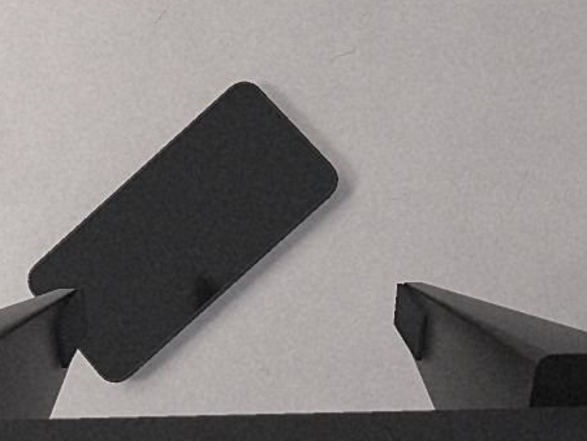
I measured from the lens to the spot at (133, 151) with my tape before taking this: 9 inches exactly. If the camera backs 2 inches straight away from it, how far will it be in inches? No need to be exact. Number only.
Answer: 11
